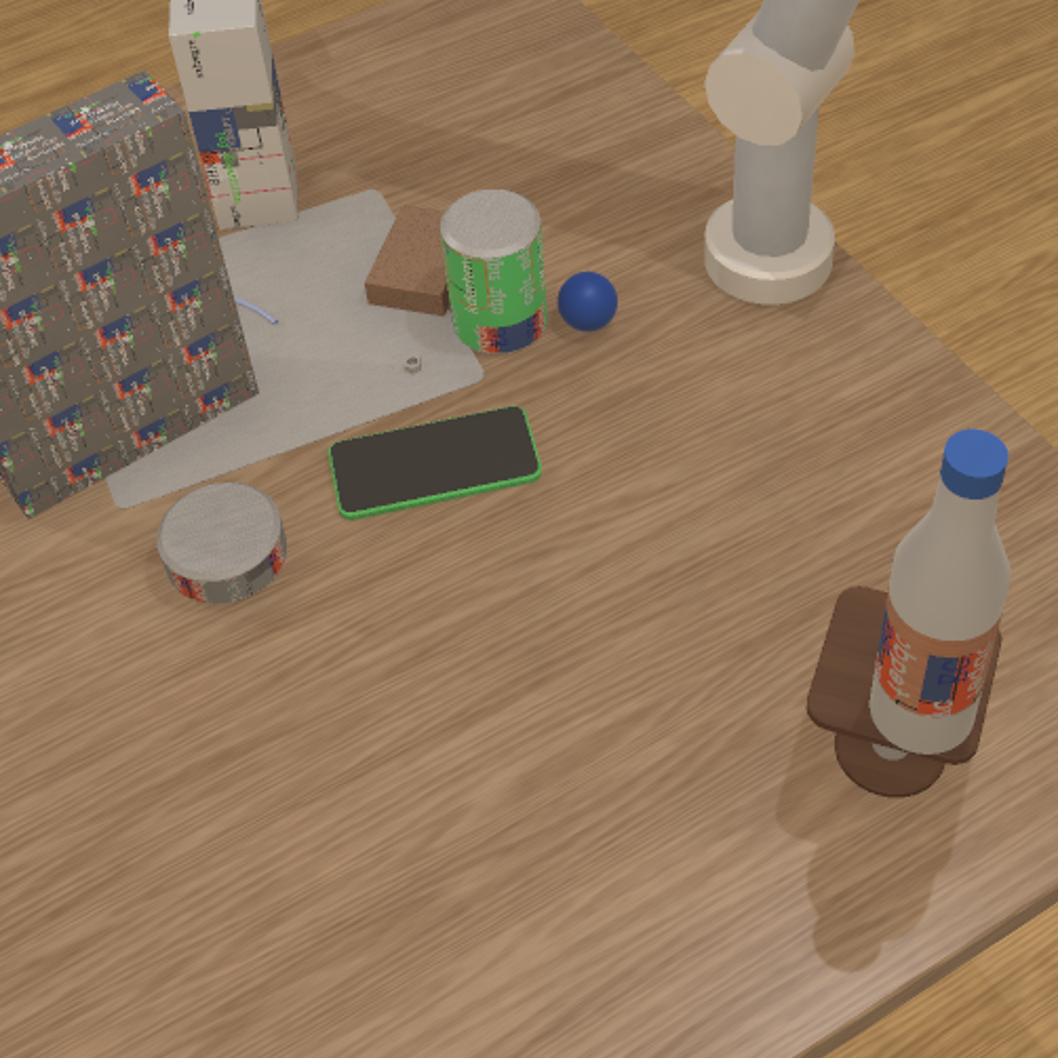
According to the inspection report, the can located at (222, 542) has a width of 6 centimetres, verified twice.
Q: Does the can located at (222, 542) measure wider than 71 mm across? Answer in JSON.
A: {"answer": false}
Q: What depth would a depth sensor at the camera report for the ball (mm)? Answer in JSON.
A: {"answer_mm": 942}
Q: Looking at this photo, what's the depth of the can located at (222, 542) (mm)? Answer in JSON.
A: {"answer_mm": 845}
